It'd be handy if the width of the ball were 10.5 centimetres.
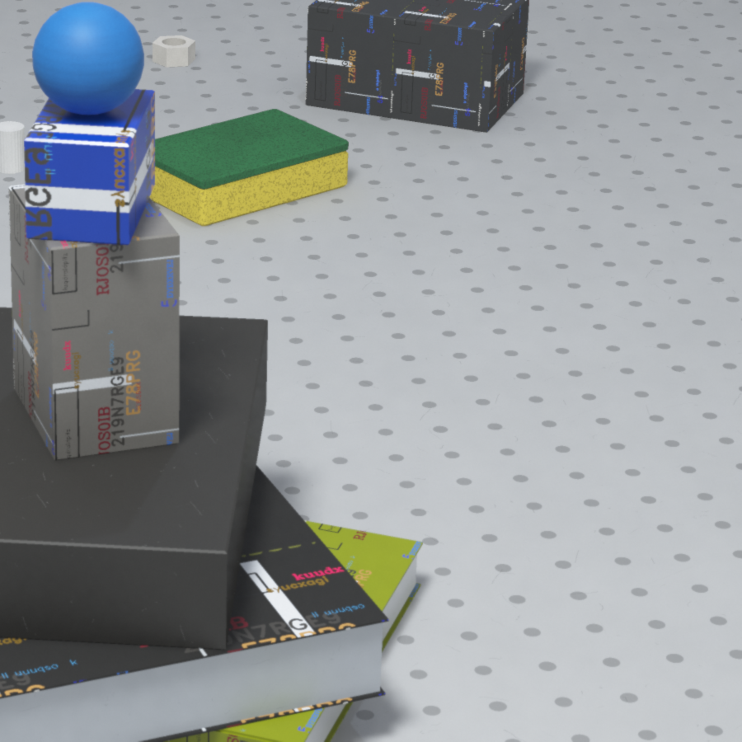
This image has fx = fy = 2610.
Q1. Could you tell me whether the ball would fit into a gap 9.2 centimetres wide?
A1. Yes.

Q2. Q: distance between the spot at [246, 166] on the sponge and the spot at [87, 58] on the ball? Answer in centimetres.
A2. 54.4 centimetres

